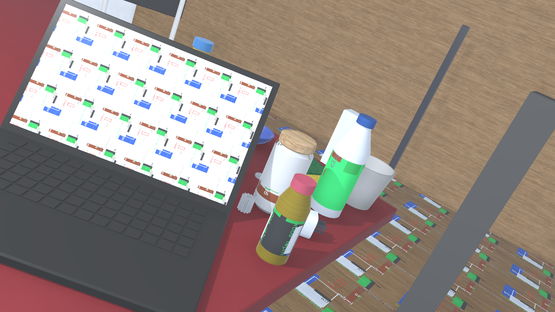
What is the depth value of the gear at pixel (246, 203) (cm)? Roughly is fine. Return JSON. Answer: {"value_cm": 67}
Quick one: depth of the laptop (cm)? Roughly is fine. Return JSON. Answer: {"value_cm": 62}
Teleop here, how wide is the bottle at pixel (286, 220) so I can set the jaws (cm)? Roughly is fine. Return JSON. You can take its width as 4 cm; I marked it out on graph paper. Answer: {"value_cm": 4}
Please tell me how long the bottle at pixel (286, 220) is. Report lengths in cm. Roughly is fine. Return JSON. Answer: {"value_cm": 12}
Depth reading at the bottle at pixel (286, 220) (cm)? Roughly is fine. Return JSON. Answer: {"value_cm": 53}
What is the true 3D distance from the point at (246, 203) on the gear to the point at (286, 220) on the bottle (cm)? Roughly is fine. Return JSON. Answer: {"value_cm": 12}
